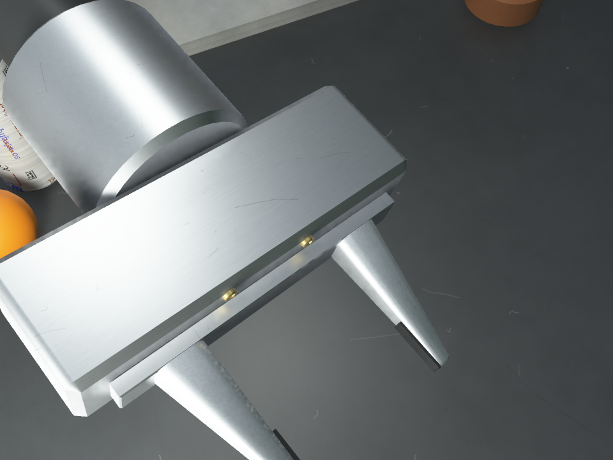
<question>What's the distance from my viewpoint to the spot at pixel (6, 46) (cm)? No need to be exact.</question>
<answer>23 cm, roughly.</answer>
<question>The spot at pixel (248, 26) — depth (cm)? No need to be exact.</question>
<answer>Maybe 58 cm.</answer>
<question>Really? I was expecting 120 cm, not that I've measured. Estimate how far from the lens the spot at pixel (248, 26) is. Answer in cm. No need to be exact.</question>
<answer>Estimated at 58 cm.</answer>
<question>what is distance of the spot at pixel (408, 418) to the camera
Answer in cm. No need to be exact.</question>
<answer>Maybe 42 cm.</answer>
